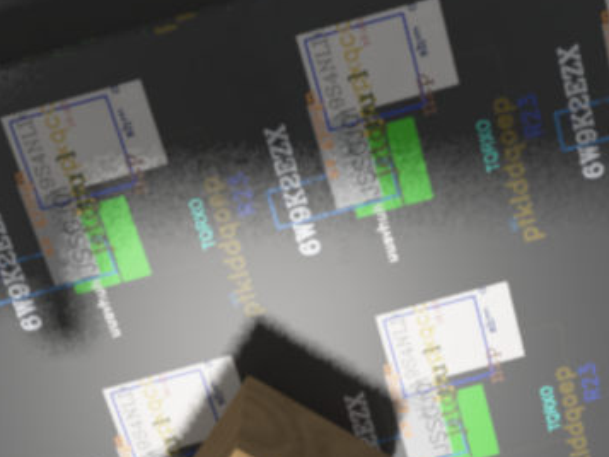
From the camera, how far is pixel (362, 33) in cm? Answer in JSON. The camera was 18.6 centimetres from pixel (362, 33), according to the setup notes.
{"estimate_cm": 18.6}
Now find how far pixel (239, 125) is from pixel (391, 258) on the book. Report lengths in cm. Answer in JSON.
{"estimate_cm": 3.6}
